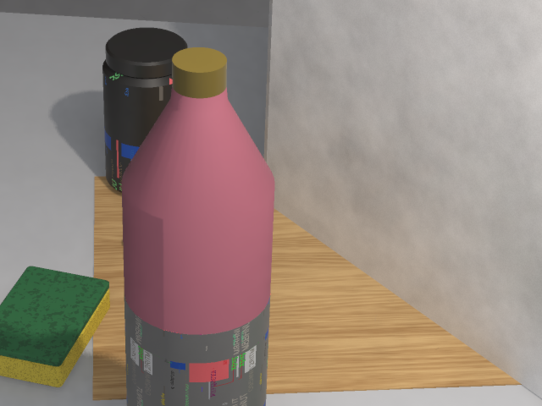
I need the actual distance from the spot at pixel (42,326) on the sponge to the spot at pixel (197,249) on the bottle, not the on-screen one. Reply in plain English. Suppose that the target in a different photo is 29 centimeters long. About 27.8 centimeters.
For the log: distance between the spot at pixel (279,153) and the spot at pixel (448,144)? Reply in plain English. That's roughly 21 centimeters.
